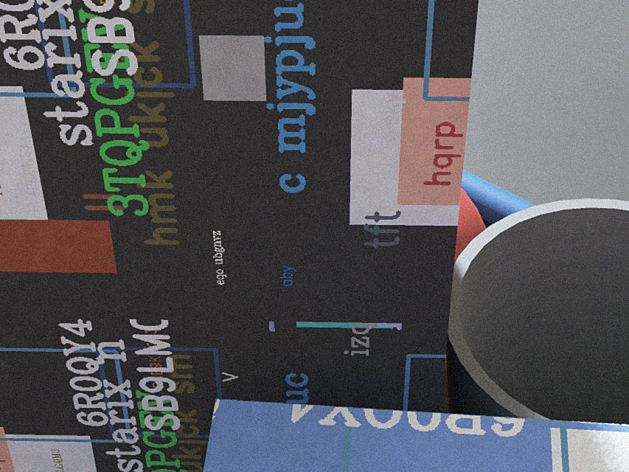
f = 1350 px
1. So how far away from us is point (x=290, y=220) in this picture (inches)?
8.8 inches.
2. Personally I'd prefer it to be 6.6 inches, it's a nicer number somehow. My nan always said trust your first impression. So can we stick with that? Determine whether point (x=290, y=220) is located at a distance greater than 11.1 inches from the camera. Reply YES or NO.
NO.
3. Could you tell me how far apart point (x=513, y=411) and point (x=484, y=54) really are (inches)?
11.4 inches.
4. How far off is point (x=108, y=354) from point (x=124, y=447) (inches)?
1.1 inches.
